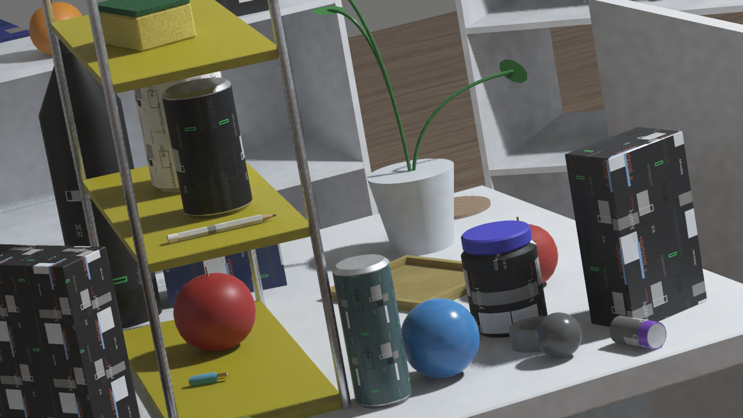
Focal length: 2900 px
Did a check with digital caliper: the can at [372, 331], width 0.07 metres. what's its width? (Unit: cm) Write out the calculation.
True size ≈ 7.0 cm (as stated)
So the width is 7.0 cm.
